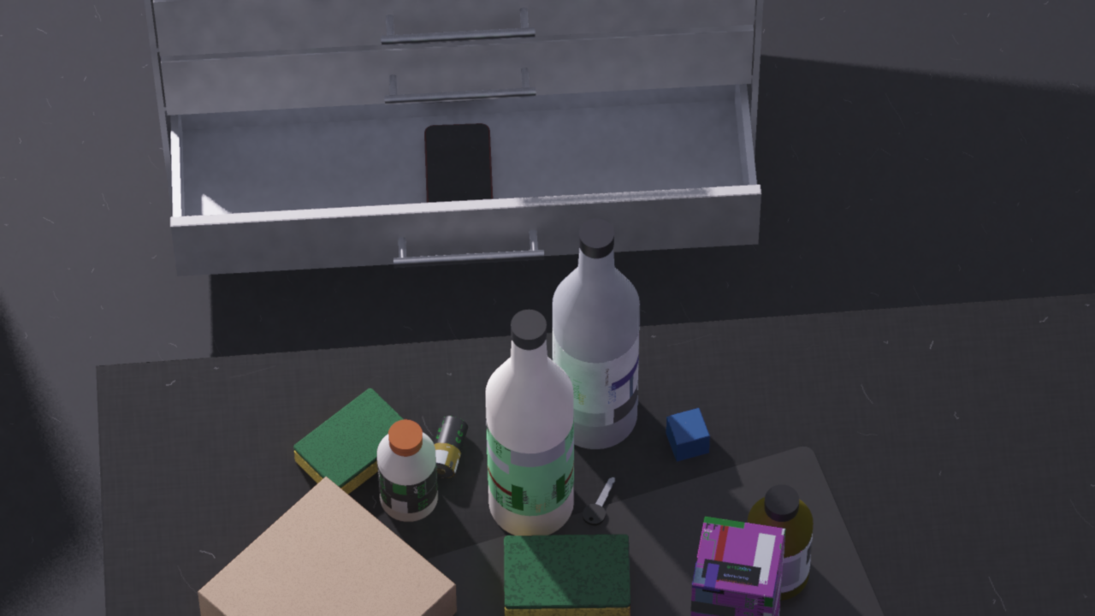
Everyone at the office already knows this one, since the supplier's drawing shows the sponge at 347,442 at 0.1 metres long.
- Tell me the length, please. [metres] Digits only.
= 0.1
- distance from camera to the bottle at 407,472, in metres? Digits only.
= 4.5
